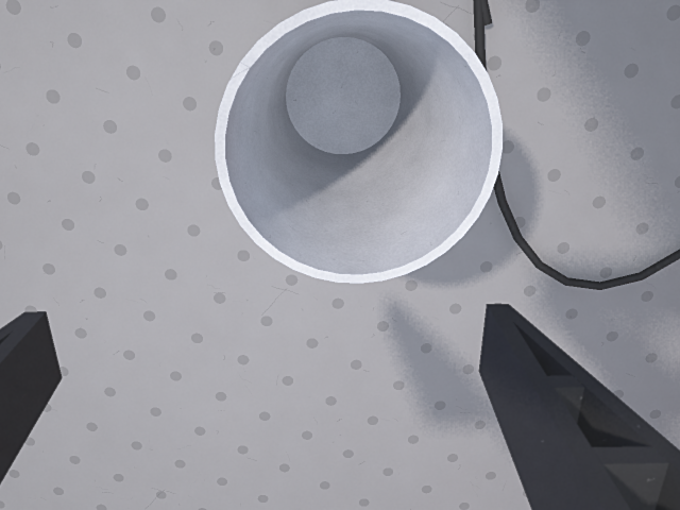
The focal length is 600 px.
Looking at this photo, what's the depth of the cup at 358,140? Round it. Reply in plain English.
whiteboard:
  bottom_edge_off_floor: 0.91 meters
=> The cup at 358,140 sits 0.28 meters from the camera.
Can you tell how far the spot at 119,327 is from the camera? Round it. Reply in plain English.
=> The depth at the spot at 119,327 is 0.32 meters.
